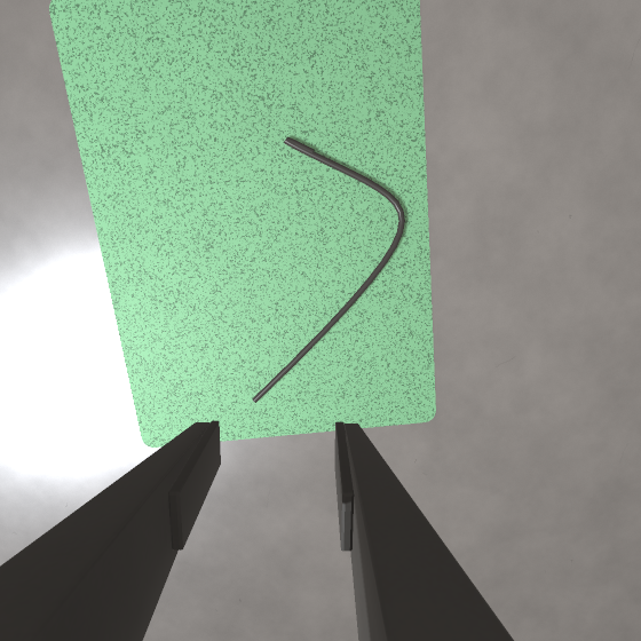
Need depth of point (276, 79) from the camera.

334 millimetres

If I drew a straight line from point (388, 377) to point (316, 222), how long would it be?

168 millimetres

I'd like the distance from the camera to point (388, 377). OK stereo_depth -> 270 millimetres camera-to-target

270 millimetres

